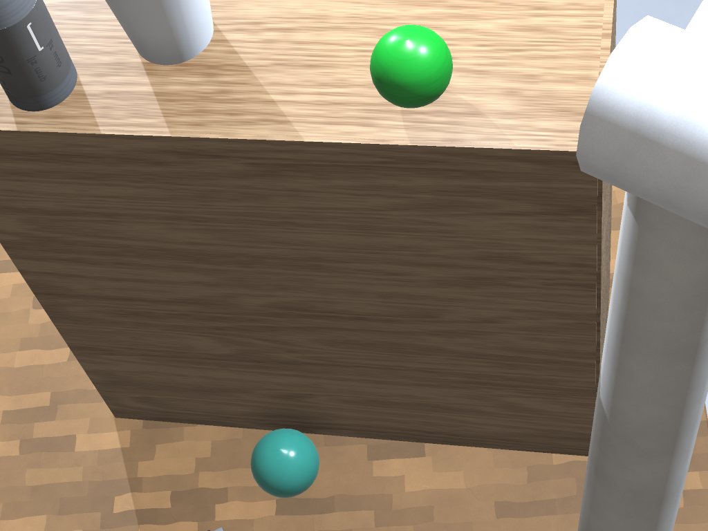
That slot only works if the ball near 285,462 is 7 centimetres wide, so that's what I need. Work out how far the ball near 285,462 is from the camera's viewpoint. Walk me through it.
Actual span ≈ 6.5 cm
Endpoints: (251, 463), (319, 463)
Span in pixels = 319 − 251 = 68 px
Focal length ≈ 1360 px
Depth = focal length × actual span / span in pixels = 1360 × 6.5 / 68 = 130.0 cm
